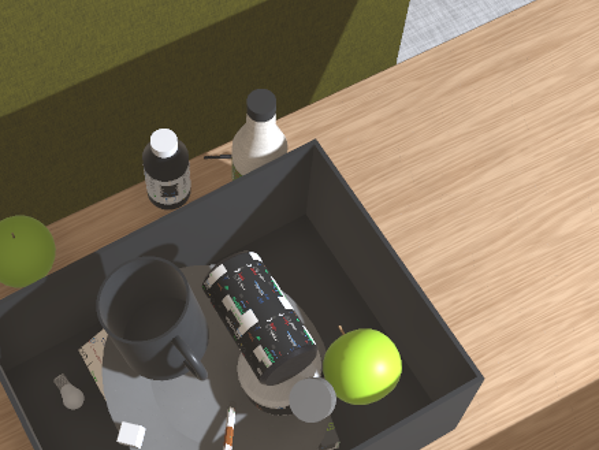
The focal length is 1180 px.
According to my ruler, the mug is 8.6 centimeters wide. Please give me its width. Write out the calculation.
Real size = 8.6 cm, as given
So the width is 8.6 cm.
